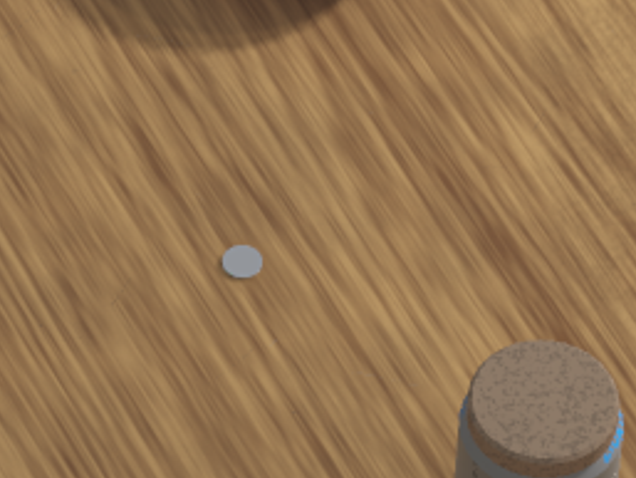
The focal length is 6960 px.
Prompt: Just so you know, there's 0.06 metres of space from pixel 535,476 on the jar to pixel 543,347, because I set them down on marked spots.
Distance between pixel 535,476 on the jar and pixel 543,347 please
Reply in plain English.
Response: I'll go with the given 0.06 metres.

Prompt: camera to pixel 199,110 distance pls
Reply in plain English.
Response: The depth is 3.18 metres.

